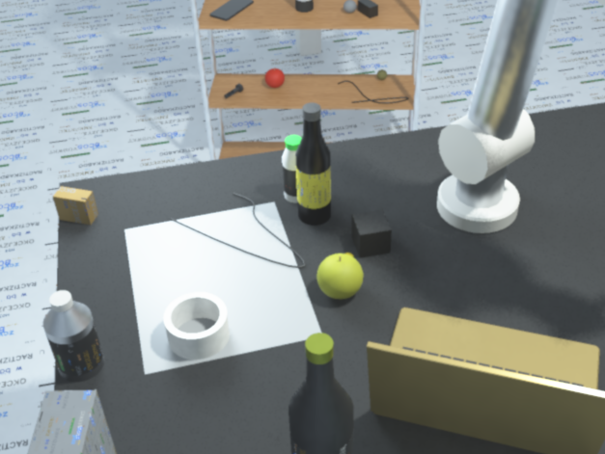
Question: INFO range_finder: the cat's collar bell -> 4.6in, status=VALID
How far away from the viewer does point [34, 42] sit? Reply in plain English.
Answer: Along the camera's viewing axis, point [34, 42] is 153.7in out.

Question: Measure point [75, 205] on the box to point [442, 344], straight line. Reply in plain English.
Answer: The segment joining point [75, 205] on the box and point [442, 344] has a length of 27.3in.

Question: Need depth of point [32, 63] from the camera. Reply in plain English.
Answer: The z-distance from the camera to point [32, 63] is 148.1in.

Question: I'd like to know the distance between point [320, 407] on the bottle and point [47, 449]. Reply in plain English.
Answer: The segment joining point [320, 407] on the bottle and point [47, 449] has a length of 11.9in.

